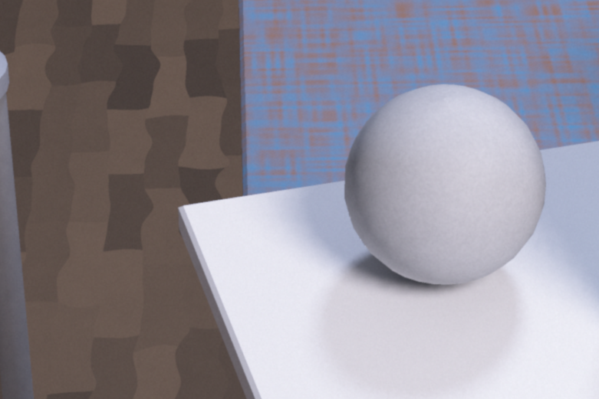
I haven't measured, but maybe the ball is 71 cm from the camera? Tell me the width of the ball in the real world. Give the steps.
Depth ≈ 43.5 cm
Edge pixels: (344, 184), (545, 184)
Apparent span = 545 - 344 = 201 px
Focal length ≈ 2070 px
Physical span = depth · apparent span / focal length = 43.5 · 201 / 2070 = 4.2 cm
